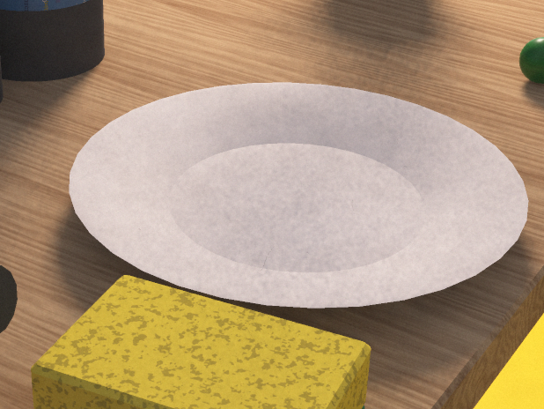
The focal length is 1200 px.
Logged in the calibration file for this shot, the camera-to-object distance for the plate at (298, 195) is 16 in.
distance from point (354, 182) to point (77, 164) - 3.7 in
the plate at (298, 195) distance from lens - 16 in
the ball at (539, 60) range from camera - 19.3 in
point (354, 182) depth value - 16.4 in
